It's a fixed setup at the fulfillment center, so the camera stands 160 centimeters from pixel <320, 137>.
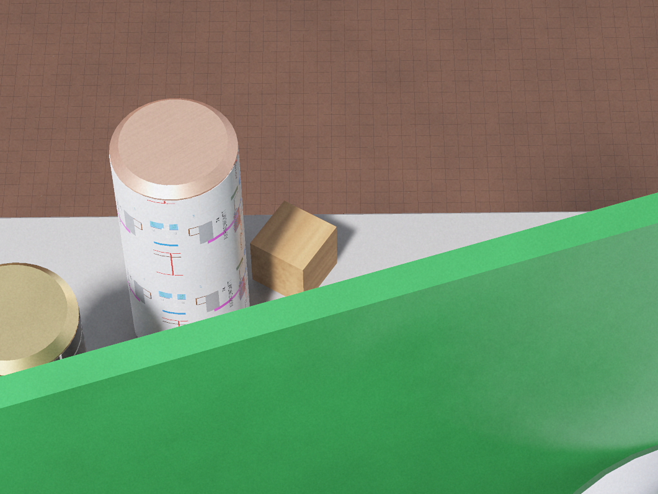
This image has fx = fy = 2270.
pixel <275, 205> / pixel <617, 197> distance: 23.6 centimeters
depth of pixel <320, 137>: 160 centimeters
